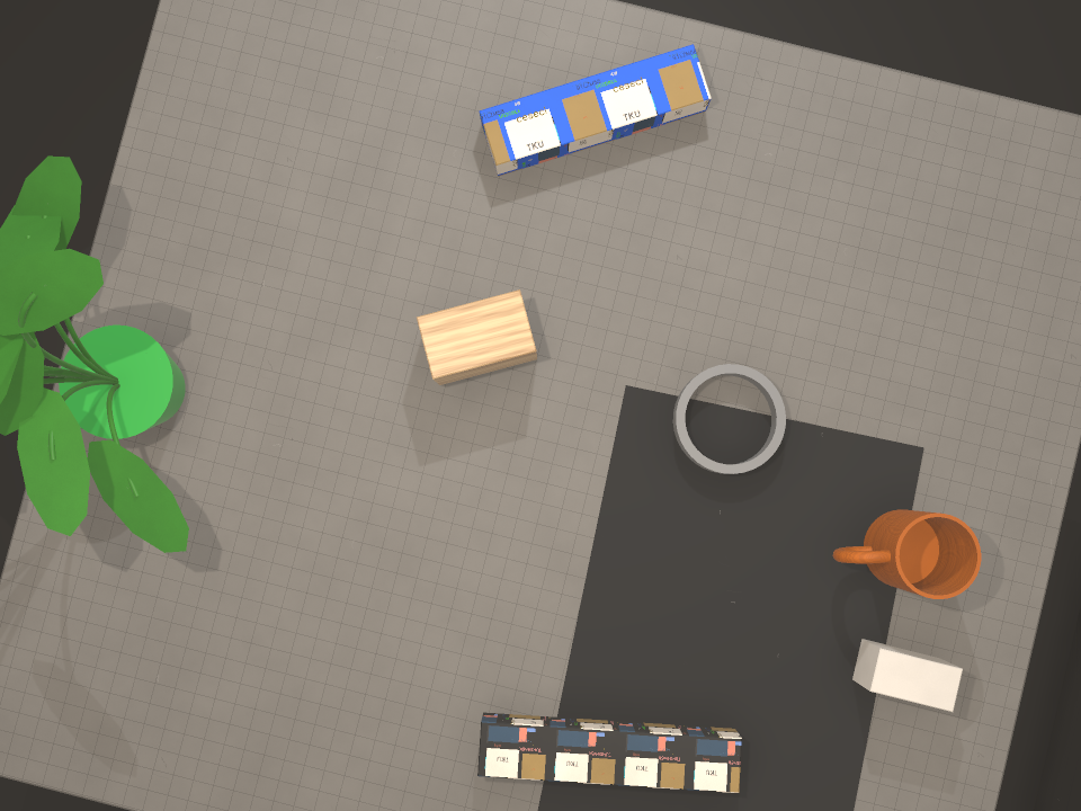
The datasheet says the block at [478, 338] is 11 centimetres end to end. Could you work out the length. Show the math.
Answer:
Actual size = 11.0 cm, as given
So the length is 11.0 cm.
